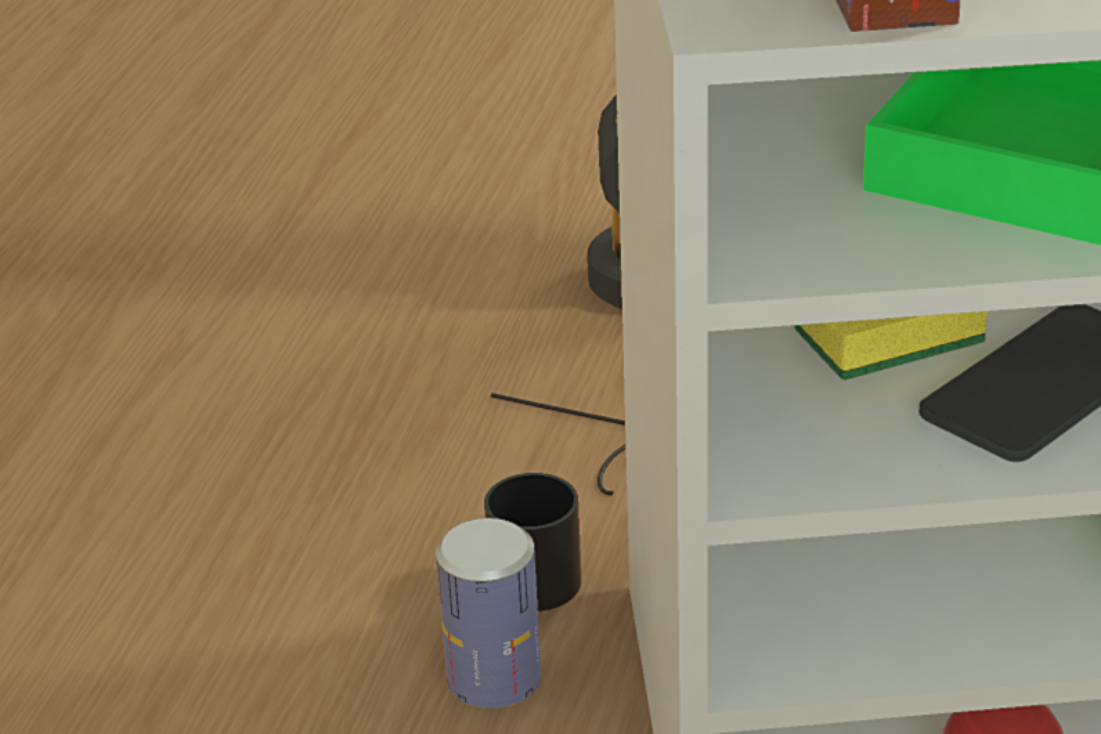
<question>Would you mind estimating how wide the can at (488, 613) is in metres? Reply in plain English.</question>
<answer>My estimate is 0.07 meters.</answer>
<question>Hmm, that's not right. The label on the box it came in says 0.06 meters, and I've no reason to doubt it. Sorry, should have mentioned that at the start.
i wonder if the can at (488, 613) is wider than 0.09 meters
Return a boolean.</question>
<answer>False</answer>
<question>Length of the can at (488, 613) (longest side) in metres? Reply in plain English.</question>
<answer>0.12 meters end to end.</answer>
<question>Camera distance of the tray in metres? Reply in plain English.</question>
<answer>That's 1.22 meters.</answer>
